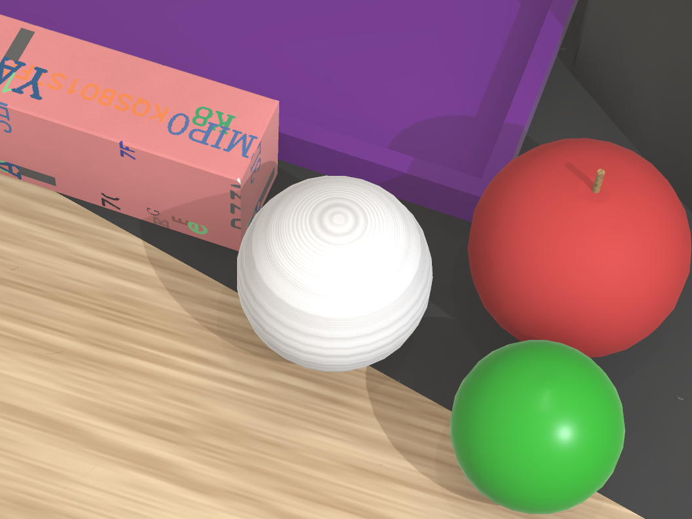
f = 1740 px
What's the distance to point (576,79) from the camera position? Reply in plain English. 68.7 cm from the camera.
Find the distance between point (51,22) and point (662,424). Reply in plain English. The distance is about 28.3 cm.
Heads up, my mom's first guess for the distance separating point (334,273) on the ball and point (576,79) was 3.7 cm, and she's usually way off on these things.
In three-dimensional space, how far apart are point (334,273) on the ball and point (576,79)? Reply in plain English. Looks like 17.5 cm.
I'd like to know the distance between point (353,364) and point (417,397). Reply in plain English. Just about 3.7 cm.
